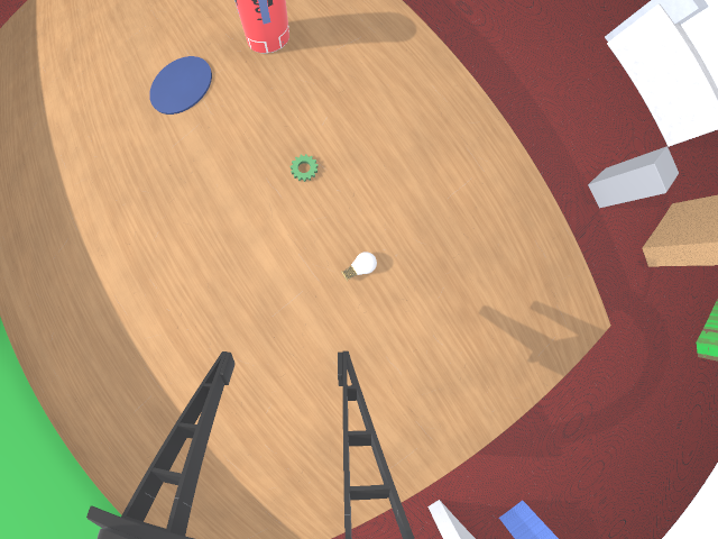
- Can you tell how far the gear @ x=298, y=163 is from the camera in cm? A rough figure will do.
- 32 cm
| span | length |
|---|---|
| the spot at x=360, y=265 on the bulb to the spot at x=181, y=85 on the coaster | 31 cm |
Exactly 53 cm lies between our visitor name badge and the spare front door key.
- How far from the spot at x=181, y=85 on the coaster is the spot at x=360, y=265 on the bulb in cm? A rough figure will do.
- 31 cm
